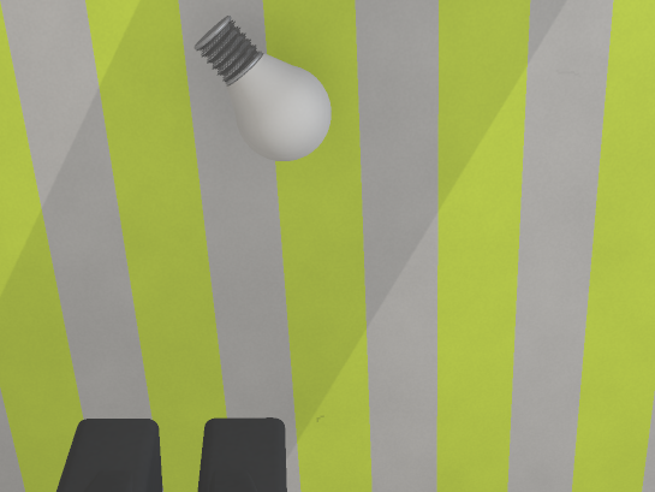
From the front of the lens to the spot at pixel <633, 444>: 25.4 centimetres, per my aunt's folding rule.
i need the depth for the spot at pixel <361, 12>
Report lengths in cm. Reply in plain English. Relative to the camera, the spot at pixel <361, 12> sits at a depth of 19.8 centimetres.
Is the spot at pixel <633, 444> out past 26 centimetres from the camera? No
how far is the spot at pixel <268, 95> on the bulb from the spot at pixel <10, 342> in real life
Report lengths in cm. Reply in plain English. The direct distance between the spot at pixel <268, 95> on the bulb and the spot at pixel <10, 342> works out to 10.5 centimetres.
